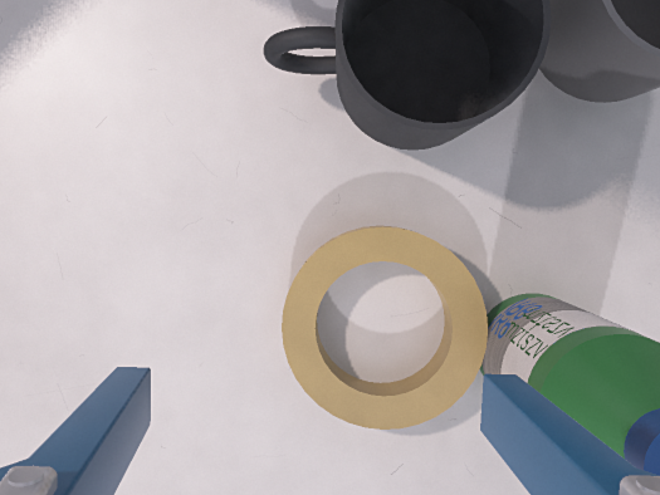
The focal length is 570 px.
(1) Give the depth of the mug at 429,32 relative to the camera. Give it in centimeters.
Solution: 32.9
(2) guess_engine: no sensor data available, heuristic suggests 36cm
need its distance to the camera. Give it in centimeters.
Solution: 32.9
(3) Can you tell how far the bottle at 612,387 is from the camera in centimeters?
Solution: 22
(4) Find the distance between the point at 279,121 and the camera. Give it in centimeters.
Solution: 33.8
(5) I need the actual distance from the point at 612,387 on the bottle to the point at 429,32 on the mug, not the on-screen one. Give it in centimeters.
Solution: 21.3
